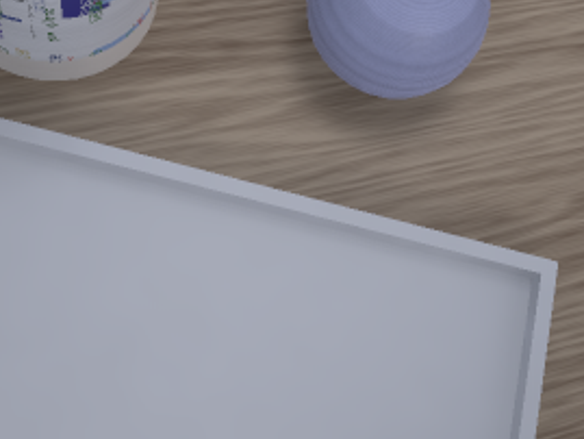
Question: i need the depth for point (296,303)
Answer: 31.9 cm

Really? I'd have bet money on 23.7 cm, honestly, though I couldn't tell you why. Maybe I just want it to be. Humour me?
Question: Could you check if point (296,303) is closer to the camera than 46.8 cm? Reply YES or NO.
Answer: YES

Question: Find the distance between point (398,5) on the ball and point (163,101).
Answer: 8.3 cm

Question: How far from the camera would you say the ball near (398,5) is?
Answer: 29.5 cm

